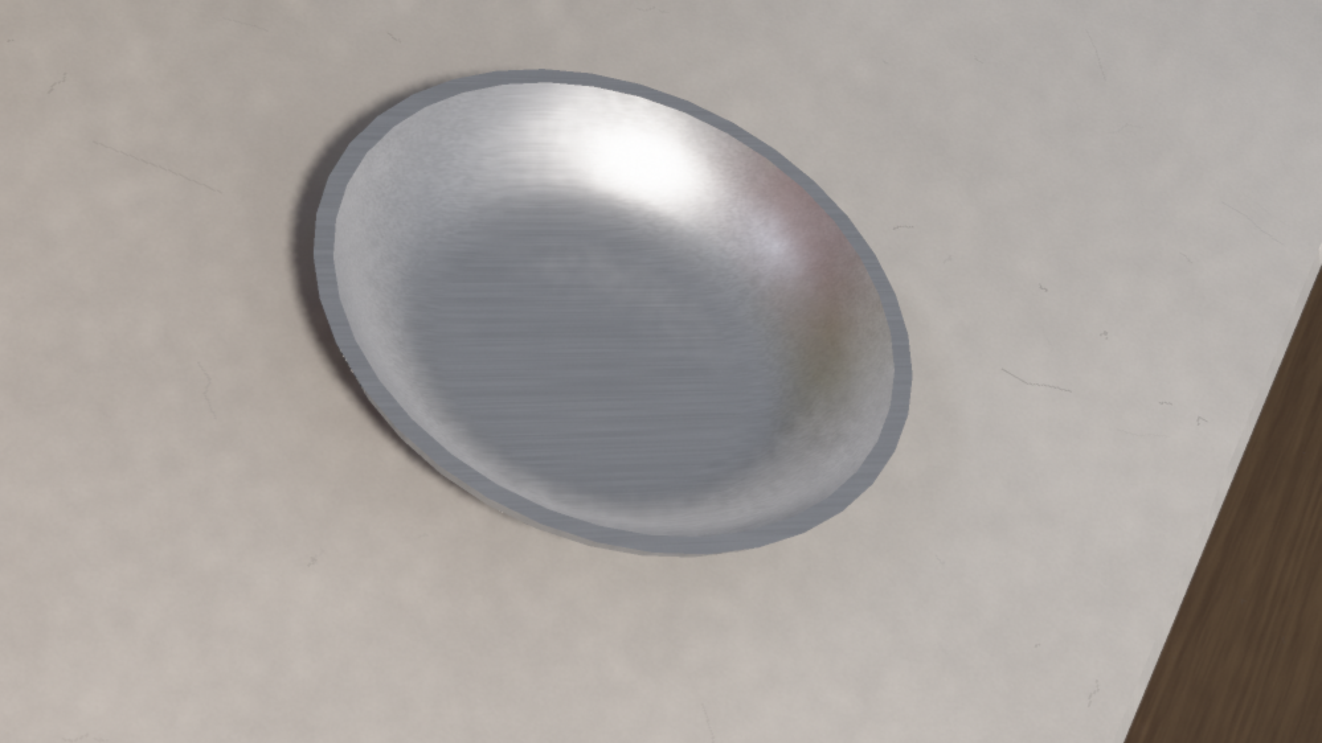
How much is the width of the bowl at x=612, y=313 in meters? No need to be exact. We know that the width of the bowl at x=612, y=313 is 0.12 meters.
0.12
